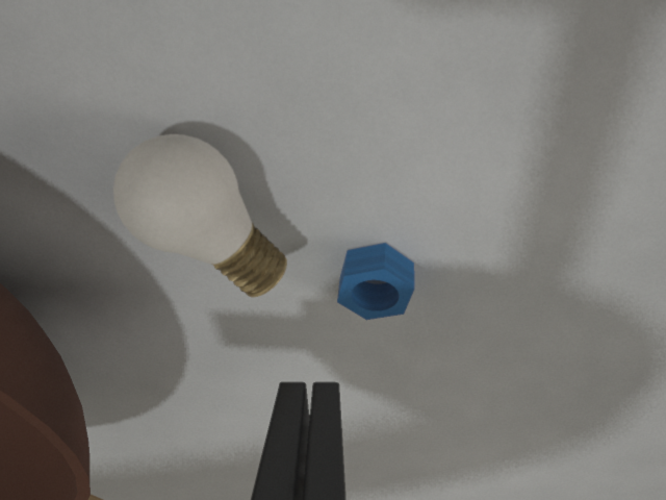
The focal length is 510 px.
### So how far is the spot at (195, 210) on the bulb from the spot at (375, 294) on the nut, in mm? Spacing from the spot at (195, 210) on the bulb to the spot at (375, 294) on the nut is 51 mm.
51 mm, as you mentioned.

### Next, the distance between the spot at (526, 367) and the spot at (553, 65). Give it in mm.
It comes to 91 mm.

